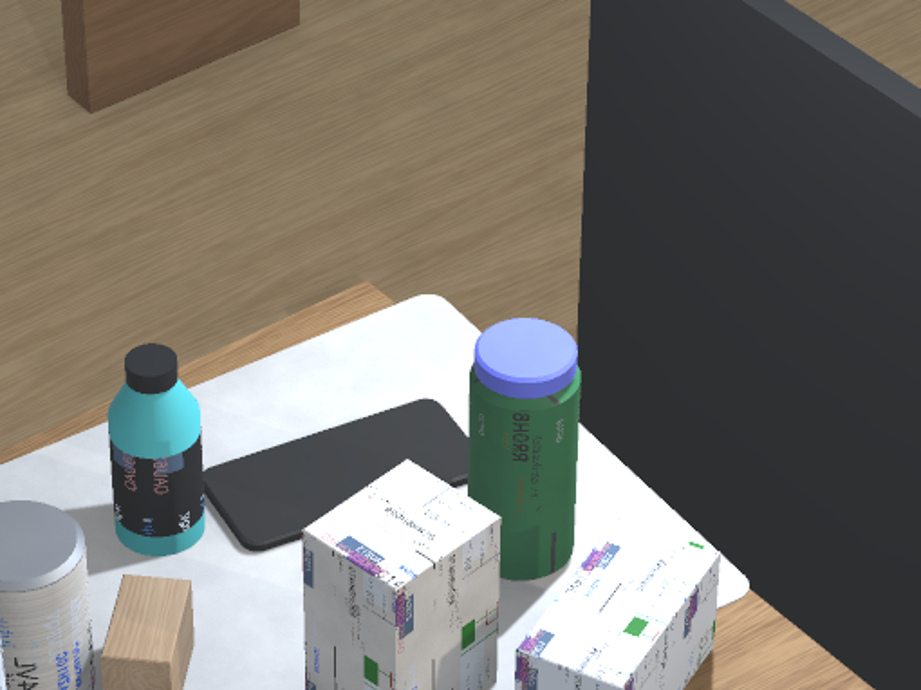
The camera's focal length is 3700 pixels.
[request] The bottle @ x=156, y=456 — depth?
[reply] About 2.11 m
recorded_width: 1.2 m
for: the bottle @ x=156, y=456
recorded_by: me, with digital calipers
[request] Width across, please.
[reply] Roughly 0.05 m. The 1.2 m figure must have the wrong number or unit.
